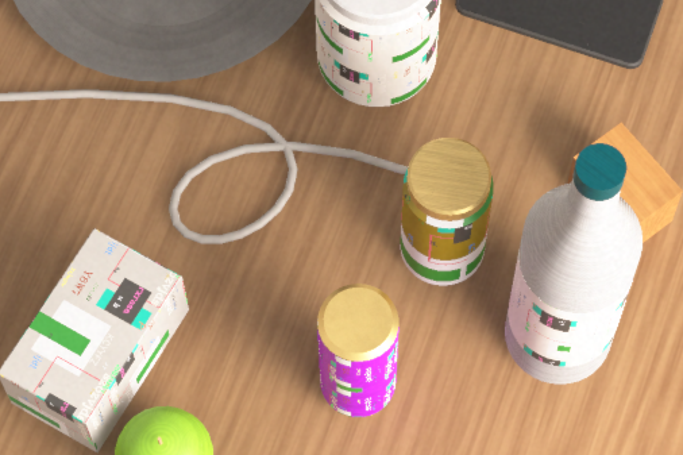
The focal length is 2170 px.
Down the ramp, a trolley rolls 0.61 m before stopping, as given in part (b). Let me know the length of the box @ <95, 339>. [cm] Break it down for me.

Depth ≈ 149.4 cm
Edges: (42, 421), (147, 257)
Apparent span = √((147 − 42)² + (421 − 257)²) = 195 px
Actual span = depth × apparent span ÷ focal length = 149.4 × 195 ÷ 2170 = 13.4 cm
